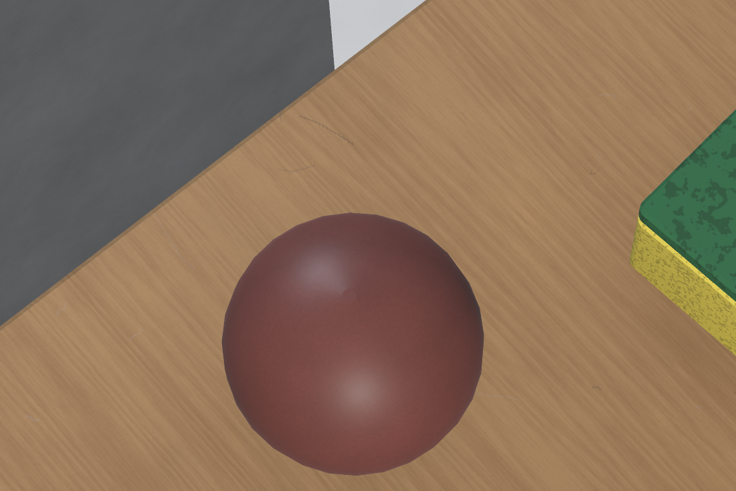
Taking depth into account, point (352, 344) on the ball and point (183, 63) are 24 inches apart.
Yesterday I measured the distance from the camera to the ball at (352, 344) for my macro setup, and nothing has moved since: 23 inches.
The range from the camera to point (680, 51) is 27 inches.
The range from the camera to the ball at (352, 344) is 23 inches.
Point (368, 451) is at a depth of 23 inches.
